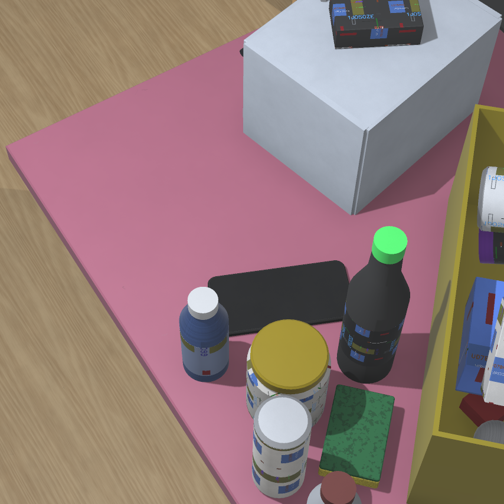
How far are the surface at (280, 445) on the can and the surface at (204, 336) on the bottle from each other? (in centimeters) 15.2
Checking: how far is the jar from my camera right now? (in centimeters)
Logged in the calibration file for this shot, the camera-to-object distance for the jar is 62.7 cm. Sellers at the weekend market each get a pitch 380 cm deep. 62.7
